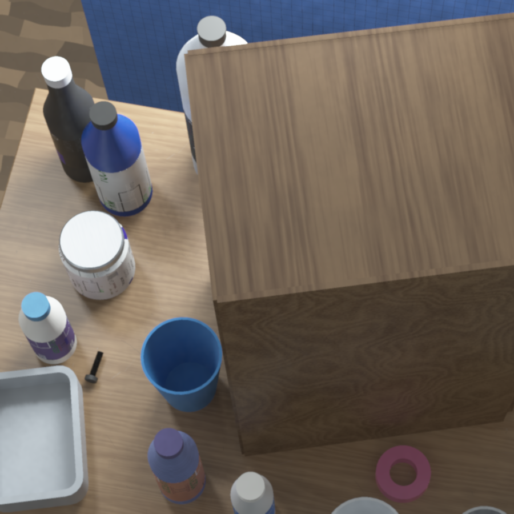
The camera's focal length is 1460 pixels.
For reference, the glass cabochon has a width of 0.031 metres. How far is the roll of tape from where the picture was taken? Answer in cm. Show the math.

Physical size: about 6.2 cm
Endpoints: (376, 474), (430, 474)
Apparent size = 430 - 376 = 54 px
Depth = focal length * physical size / apparent size = 1460 * 6.2 / 54 = 167.6 cm
